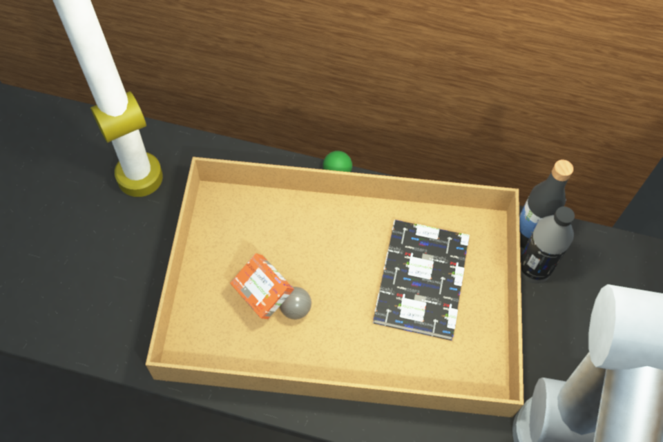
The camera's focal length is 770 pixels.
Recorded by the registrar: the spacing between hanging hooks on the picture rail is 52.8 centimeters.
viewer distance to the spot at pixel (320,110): 198.3 centimeters
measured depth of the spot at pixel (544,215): 131.9 centimeters
